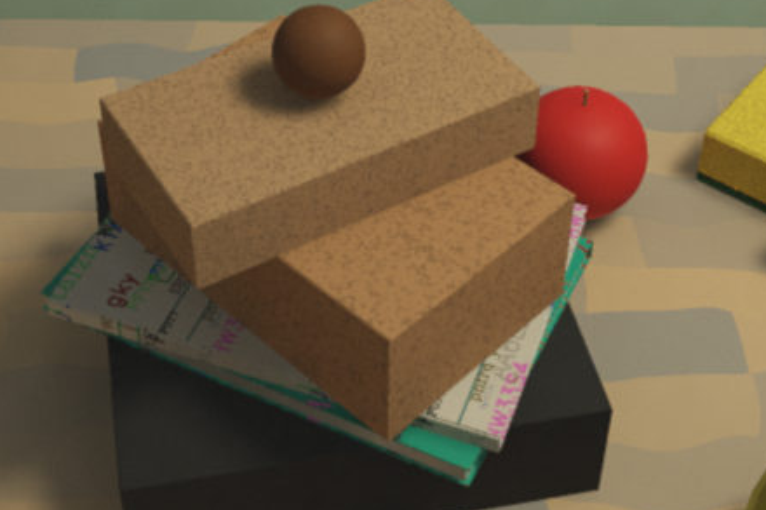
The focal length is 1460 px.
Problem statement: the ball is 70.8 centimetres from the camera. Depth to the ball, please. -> 70.8 centimetres
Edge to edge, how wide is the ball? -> About 4.5 centimetres
